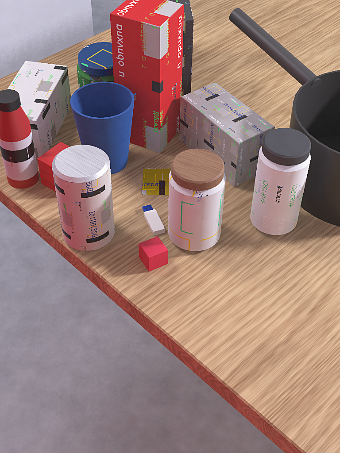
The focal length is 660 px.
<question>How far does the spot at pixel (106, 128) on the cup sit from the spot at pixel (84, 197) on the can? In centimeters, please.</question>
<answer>13.7 cm</answer>
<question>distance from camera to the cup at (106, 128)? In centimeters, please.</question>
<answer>84.8 cm</answer>
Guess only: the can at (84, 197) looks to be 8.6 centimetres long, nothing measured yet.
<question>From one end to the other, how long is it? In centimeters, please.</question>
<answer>13.2 cm</answer>
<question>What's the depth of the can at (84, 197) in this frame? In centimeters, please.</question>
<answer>74.8 cm</answer>
